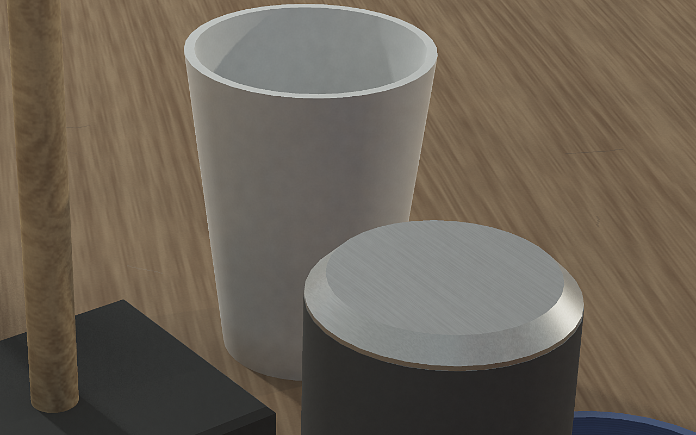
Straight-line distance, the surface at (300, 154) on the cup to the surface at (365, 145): 2 cm.
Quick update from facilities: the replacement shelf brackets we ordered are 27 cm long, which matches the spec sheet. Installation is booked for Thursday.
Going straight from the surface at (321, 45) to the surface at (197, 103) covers 6 cm.
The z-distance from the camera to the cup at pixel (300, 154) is 52 cm.
